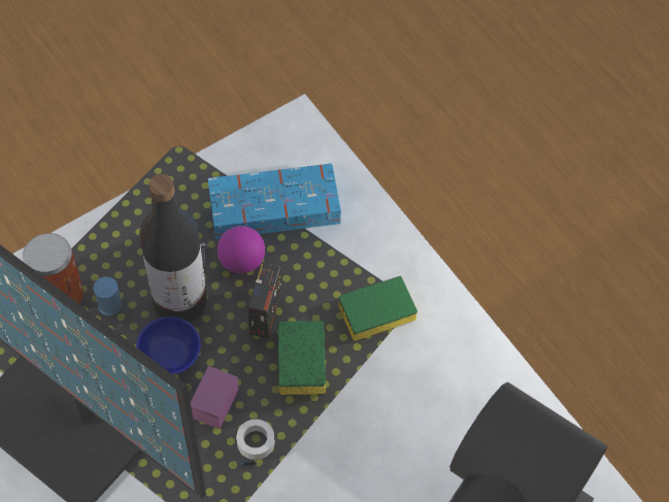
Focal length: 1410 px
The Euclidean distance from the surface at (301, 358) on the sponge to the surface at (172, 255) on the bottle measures 0.8 feet.
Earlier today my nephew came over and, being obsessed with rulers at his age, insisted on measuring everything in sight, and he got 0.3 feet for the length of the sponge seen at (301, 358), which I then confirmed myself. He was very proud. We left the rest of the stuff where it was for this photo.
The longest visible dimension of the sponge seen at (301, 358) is 0.3 feet.
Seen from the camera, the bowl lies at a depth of 5.8 feet.
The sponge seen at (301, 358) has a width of 0.2 feet.
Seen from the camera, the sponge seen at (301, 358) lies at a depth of 5.7 feet.
